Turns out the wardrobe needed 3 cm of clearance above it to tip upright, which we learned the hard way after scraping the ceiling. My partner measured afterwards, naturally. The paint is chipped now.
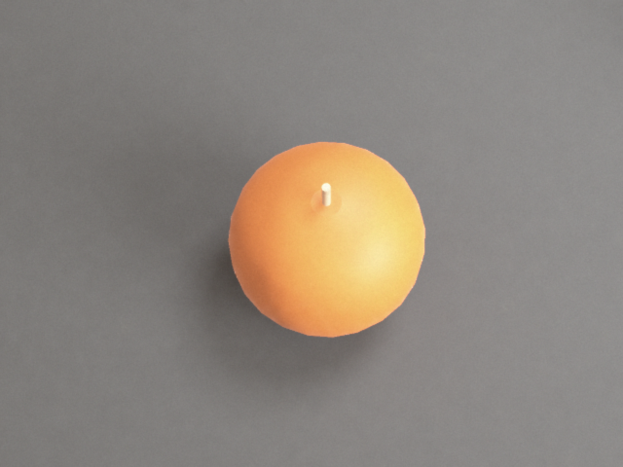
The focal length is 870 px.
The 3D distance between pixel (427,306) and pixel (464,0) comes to 13.1 cm.
